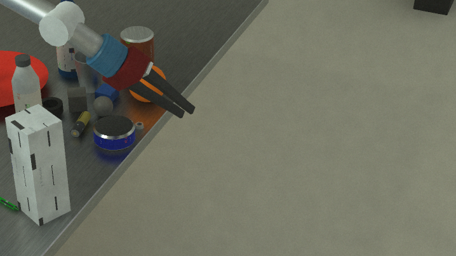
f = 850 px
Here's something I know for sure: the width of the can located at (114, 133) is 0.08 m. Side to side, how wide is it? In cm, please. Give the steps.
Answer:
Real span = 8.0 cm (from the question)
So the width is 8.0 cm.
